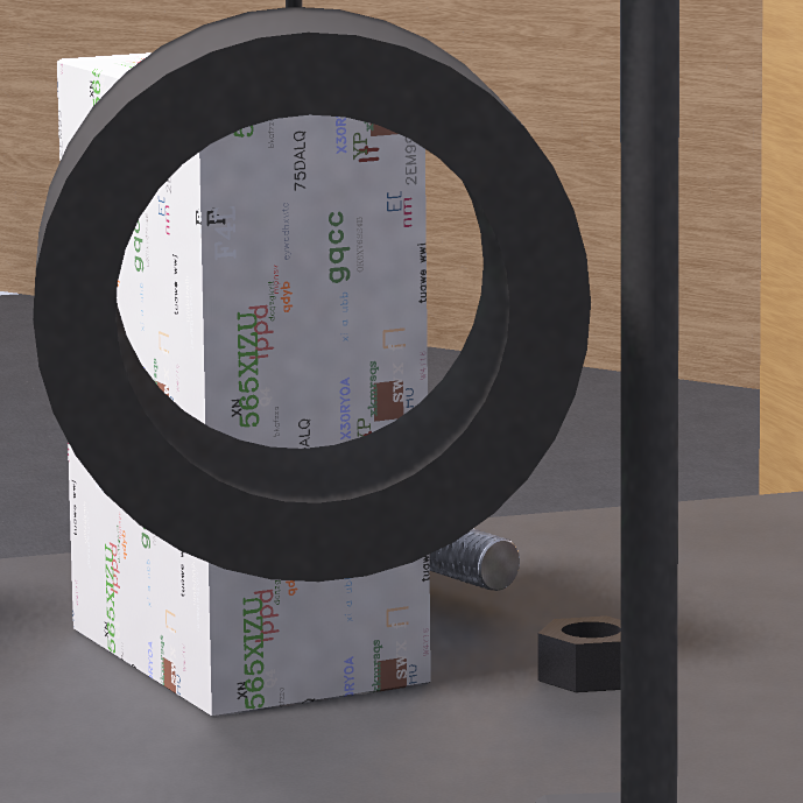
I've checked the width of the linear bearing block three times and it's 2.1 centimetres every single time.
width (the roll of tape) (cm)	10.7
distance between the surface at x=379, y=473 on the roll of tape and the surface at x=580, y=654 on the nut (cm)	26.6
